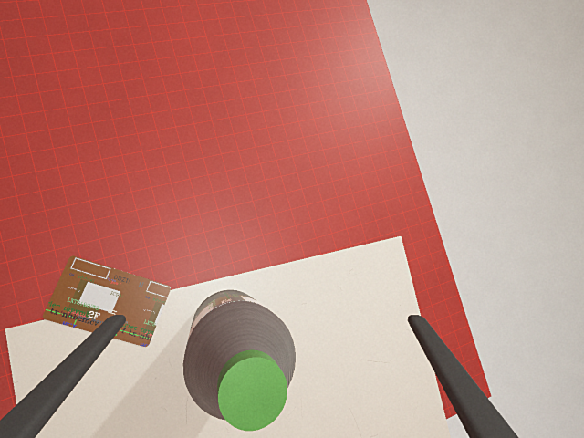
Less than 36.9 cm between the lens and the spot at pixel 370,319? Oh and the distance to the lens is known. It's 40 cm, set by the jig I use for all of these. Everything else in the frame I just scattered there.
no
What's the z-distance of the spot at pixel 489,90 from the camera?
approx. 171.5 cm
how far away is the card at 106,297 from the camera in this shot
approx. 33.5 cm
